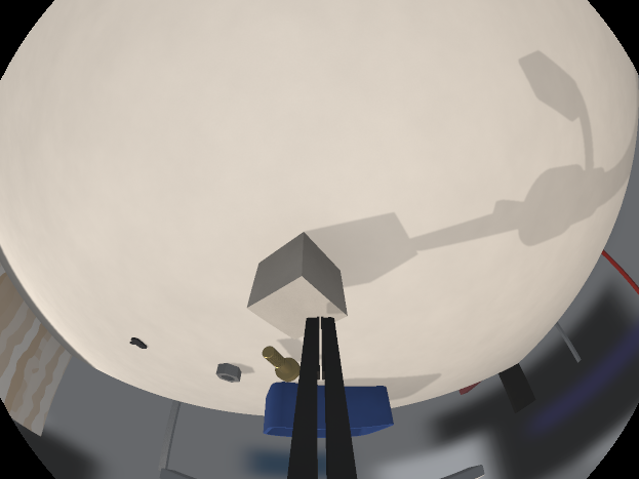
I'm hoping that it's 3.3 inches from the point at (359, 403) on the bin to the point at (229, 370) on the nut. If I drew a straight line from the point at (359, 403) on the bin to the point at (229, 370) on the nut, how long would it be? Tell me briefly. Looks like 8.4 inches.
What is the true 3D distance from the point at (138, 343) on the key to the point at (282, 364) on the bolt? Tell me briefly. It's about 9.9 inches.
